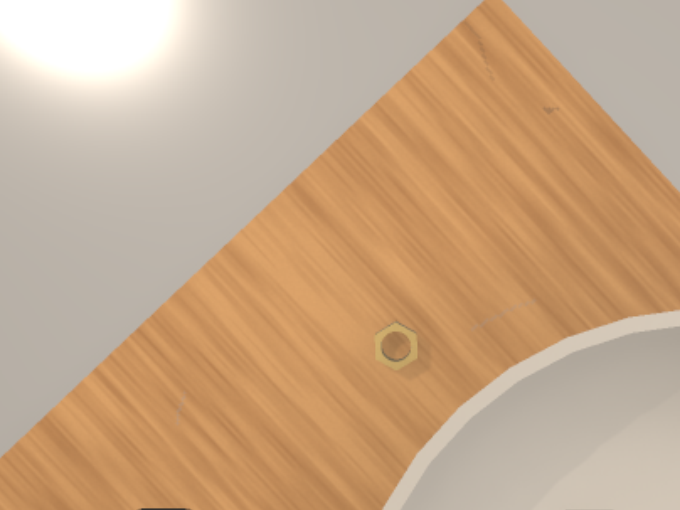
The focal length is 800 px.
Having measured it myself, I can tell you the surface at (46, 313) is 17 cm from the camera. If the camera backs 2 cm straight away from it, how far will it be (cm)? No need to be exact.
19
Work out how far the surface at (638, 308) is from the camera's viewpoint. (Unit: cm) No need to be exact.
16
